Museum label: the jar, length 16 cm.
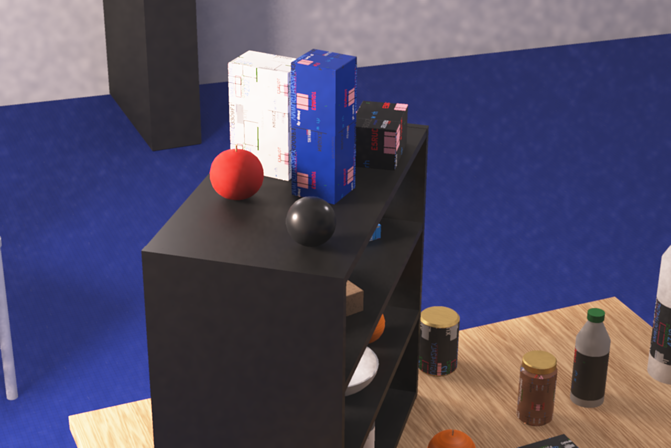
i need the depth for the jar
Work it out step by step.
Real span ≈ 16.0 cm, as given
Edges: (533, 425), (540, 350)
Apparent span = √((540 - 533)² + (425 - 350)²) = 75 px
Focal length ≈ 1340 px
Distance from the camera = focal length × real span / apparent span = 1340 × 16.0 / 75 = 285.9 cm
